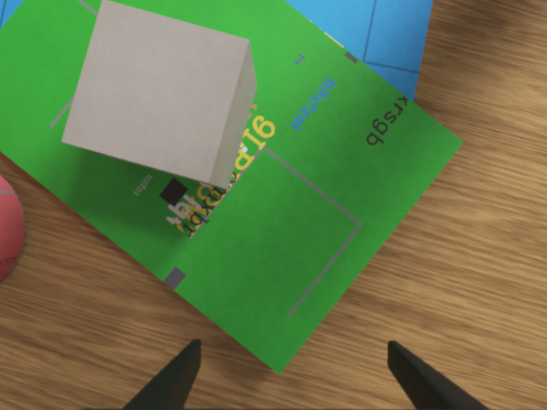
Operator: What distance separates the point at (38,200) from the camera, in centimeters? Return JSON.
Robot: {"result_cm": 21.9}
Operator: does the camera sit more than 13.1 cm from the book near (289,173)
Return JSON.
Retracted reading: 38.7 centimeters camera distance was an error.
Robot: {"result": true}
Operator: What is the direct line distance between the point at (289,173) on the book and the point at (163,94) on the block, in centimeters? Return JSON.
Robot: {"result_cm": 8}
